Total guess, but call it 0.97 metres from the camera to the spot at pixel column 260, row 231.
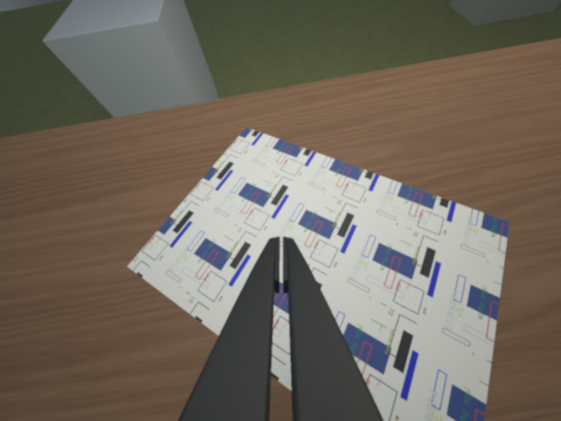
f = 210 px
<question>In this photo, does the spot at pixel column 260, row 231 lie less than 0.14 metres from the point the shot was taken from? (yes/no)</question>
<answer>no</answer>
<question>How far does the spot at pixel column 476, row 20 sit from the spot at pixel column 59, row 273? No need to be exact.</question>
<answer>3.02 metres</answer>
